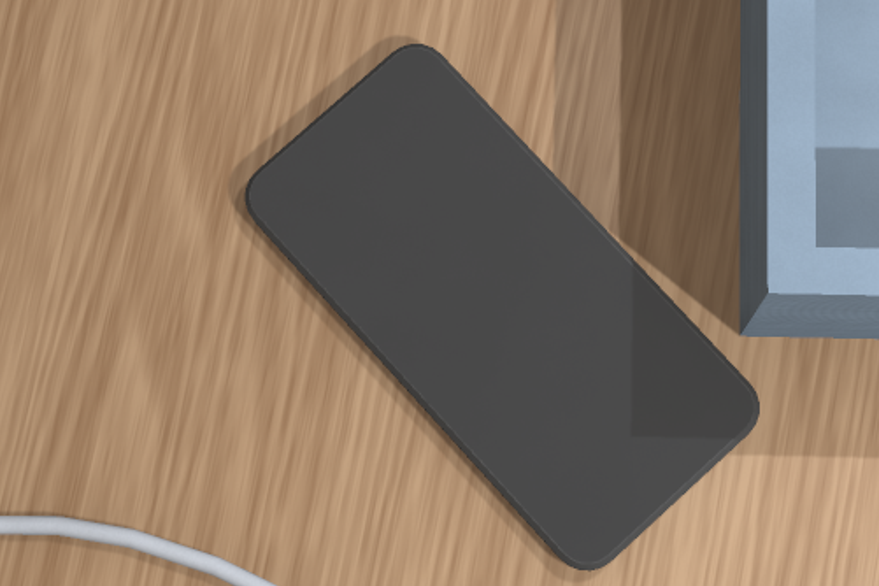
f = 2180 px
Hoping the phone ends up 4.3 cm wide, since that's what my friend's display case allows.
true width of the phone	7.4 cm
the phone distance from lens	63.2 cm
